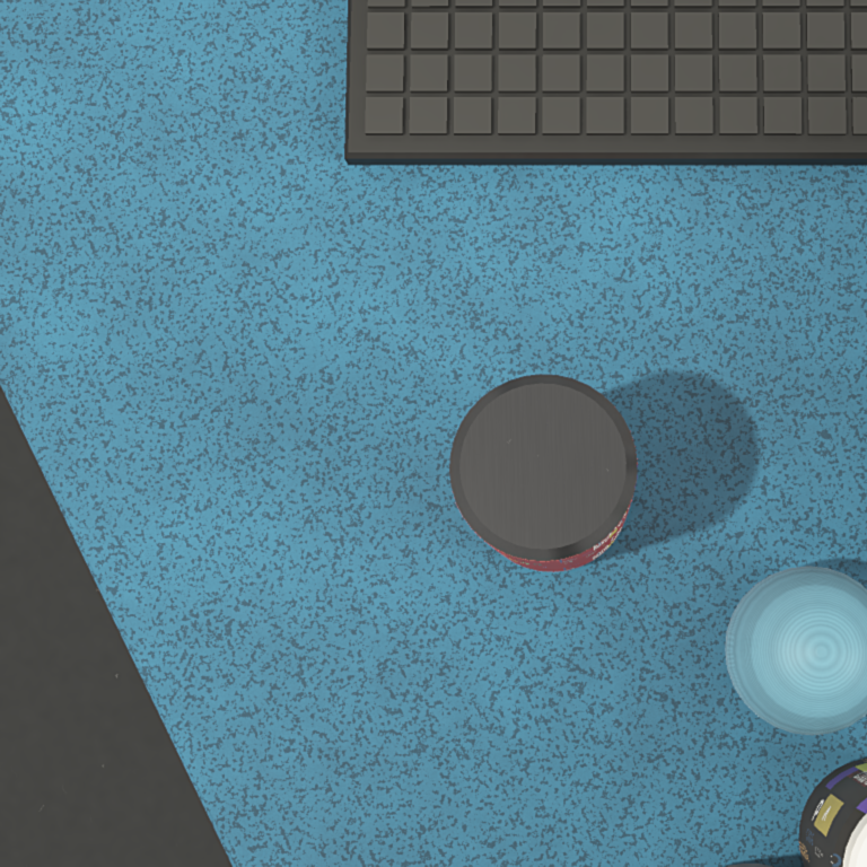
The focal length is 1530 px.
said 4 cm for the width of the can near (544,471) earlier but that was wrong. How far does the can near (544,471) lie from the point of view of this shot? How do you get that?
Real size ≈ 6.9 cm
Edges: (477, 401), (614, 539)
Apparent size = √((614 - 477)² + (539 - 401)²) = 194 px
Distance = focal length · real size / apparent size = 1530 · 6.9 / 194 = 54.4 cm
